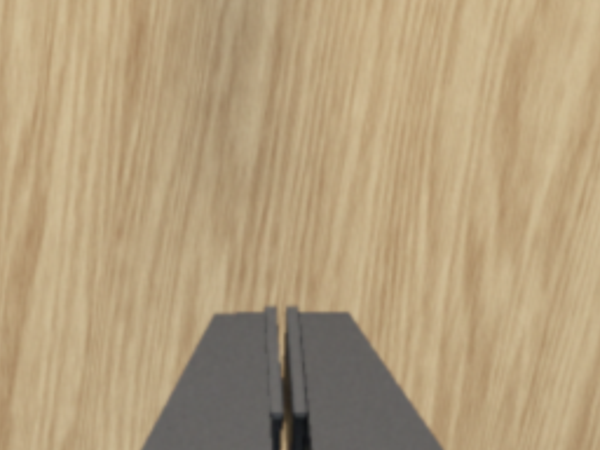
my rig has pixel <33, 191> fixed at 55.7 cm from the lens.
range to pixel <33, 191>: 55.7 cm
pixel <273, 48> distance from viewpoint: 53.6 cm
